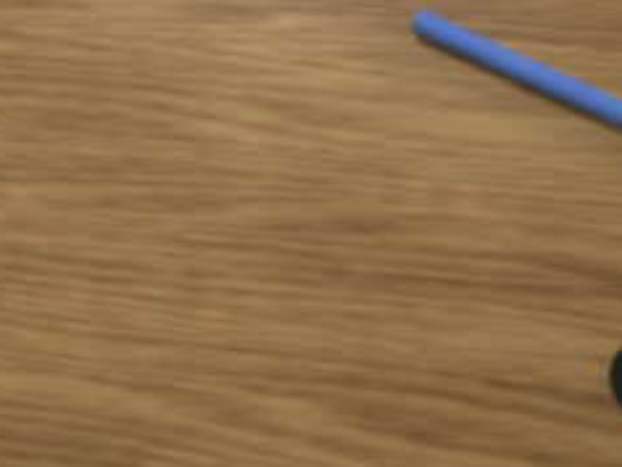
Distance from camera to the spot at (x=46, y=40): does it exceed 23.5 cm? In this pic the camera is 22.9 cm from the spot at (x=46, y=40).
No
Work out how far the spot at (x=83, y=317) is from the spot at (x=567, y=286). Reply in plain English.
Straight line: 13.8 cm.
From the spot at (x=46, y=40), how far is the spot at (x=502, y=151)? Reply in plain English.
13.4 cm
